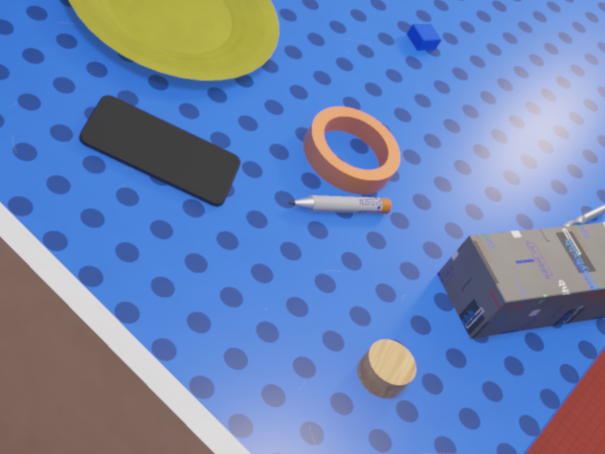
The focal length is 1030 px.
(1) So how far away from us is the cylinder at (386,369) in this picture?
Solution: About 92.5 centimetres
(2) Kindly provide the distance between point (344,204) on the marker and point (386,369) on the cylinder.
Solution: About 19.9 centimetres
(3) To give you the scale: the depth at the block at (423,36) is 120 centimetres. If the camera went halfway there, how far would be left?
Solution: 60 centimetres
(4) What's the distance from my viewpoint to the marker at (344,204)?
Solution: About 98.3 centimetres
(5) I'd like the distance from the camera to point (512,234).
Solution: About 97.3 centimetres
